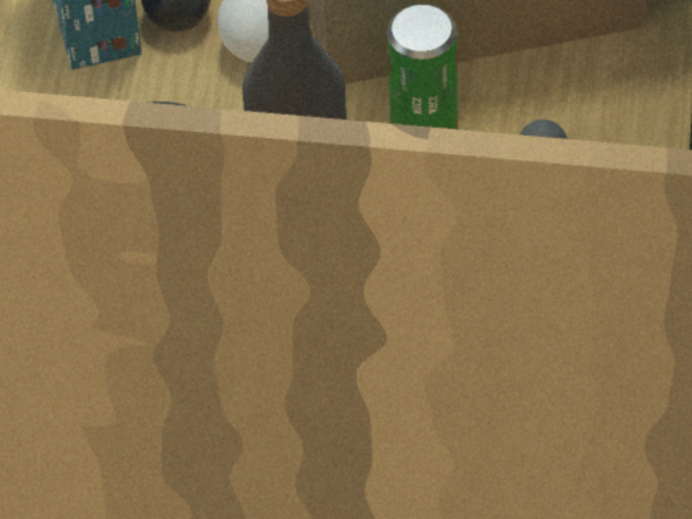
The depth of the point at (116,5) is 2.94 metres.
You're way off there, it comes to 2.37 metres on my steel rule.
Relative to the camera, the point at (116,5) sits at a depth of 2.37 metres.
